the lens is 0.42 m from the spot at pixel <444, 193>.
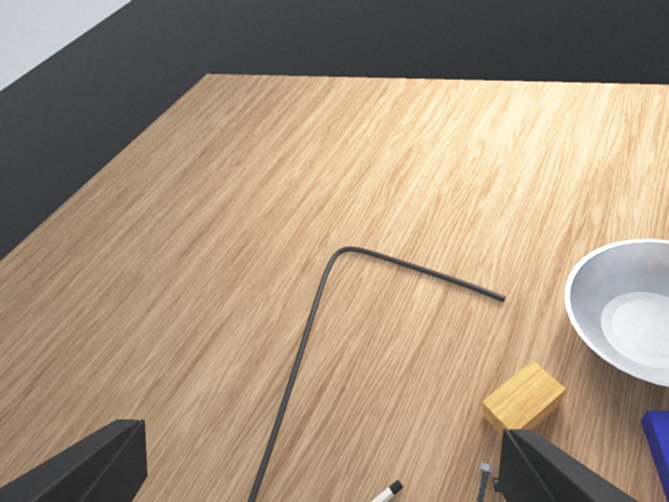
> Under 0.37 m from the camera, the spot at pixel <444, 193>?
no
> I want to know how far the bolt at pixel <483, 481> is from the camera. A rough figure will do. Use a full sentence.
The camera depth at the bolt at pixel <483, 481> is 0.26 m.
